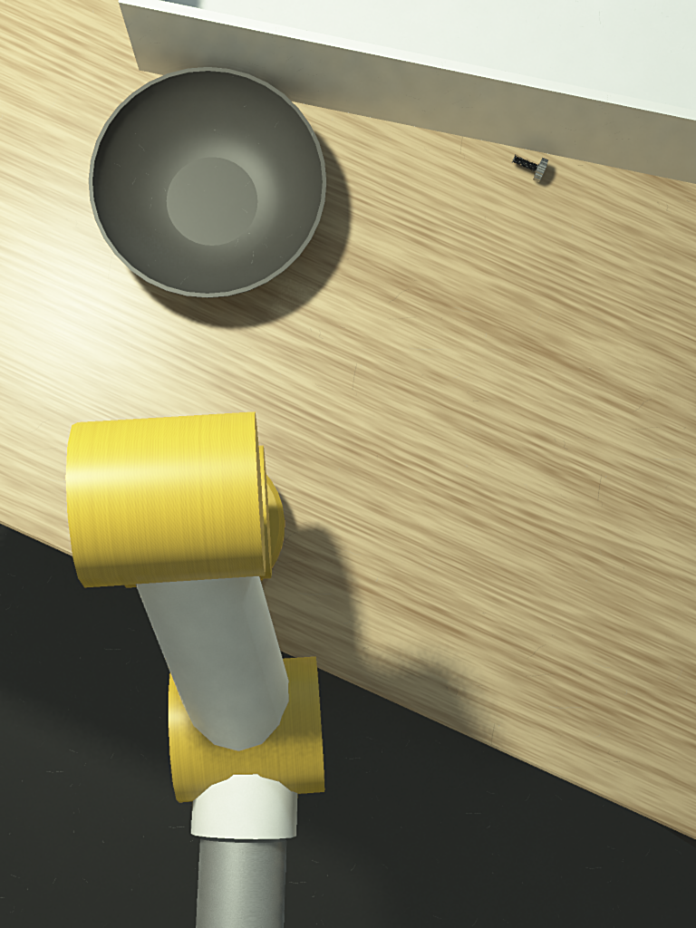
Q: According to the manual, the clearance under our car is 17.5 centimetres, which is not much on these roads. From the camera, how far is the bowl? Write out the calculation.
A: Actual size ~ 17.8 cm
Edge pixels: (102, 129), (312, 234)
Apparent size = sqrt((312 - 102)**2 + (234 - 129)**2) = 235 px
Focal length ~ 1290 px
Depth = focal length * actual size / apparent size = 1290 * 17.8 / 235 = 97.7 cm
